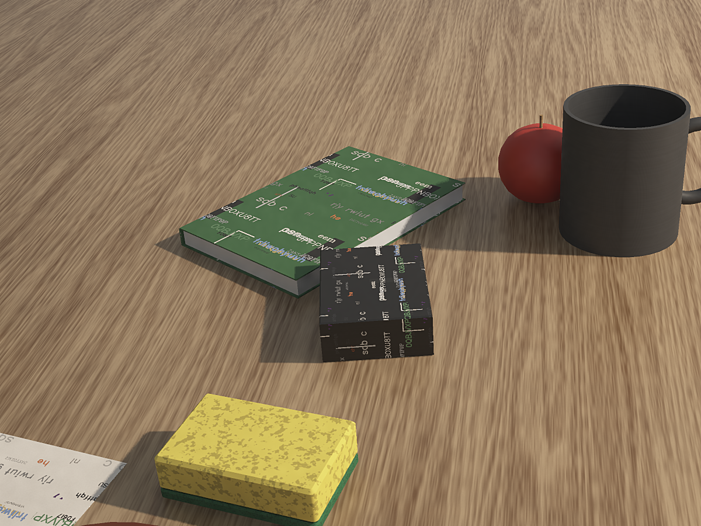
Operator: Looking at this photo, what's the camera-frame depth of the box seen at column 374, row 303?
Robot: about 641 mm
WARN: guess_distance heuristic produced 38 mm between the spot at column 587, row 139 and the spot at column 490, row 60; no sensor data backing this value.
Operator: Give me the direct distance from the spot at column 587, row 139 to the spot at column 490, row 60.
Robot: about 429 mm
